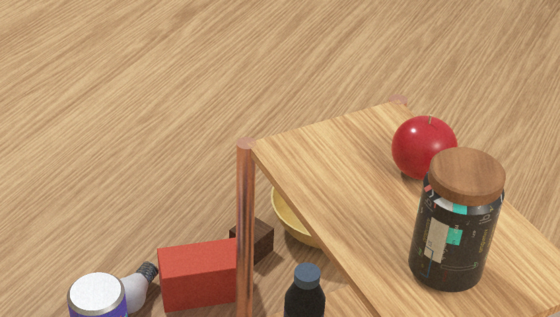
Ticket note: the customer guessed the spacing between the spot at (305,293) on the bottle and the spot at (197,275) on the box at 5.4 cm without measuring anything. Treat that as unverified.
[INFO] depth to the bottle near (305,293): 92.8 cm.
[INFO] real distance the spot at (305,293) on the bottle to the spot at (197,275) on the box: 17.7 cm.
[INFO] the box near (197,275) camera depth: 104.3 cm.
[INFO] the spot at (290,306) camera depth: 94.2 cm.
